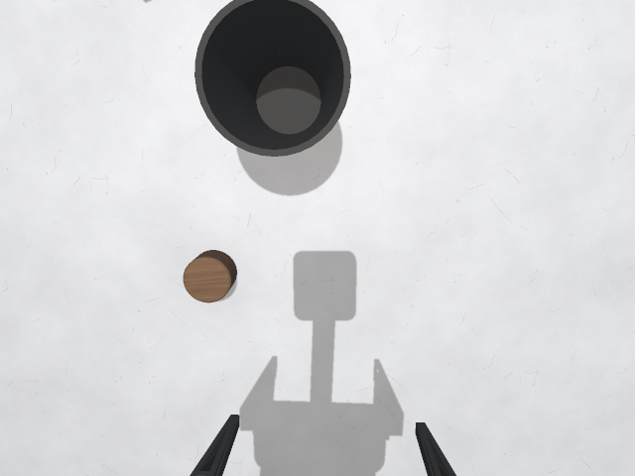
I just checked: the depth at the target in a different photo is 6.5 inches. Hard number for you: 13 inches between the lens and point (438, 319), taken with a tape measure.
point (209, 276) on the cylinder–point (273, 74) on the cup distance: 6 inches
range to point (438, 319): 13 inches
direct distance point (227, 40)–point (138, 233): 7 inches
